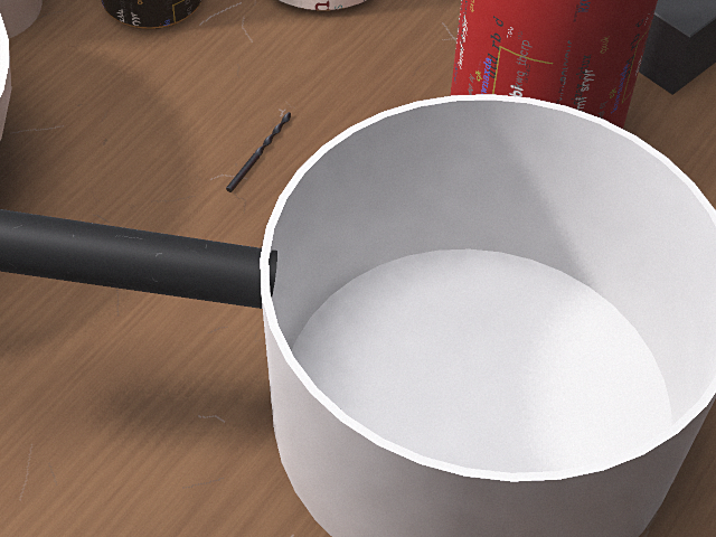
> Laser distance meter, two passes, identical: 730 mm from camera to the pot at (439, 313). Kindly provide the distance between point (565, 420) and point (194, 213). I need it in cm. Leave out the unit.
24.3
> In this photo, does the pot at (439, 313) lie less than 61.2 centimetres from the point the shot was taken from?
No.
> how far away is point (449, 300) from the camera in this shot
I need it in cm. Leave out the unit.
73.6
